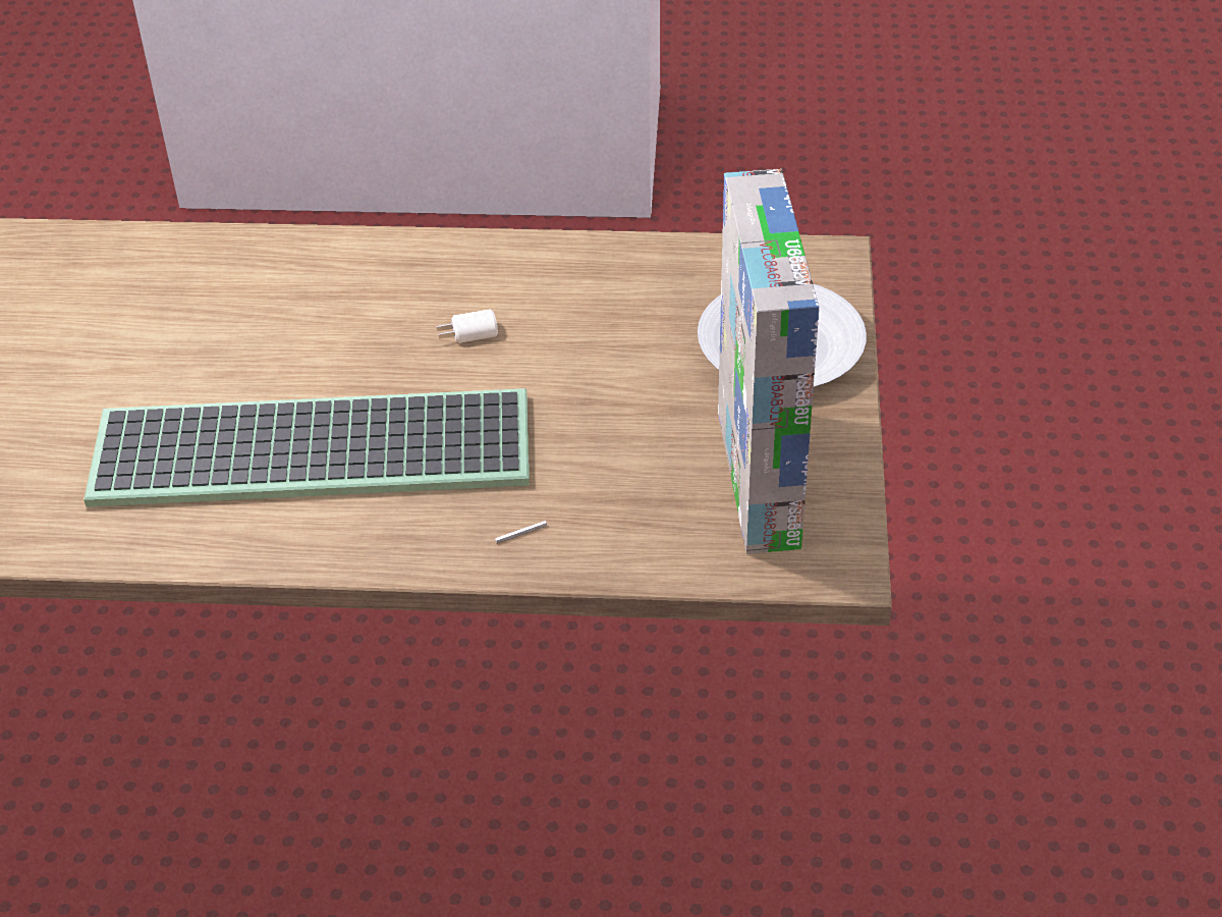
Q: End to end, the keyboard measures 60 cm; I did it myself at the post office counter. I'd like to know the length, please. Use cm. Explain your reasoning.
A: True size = 60.0 cm (as stated)
Answer: 60.0 cm
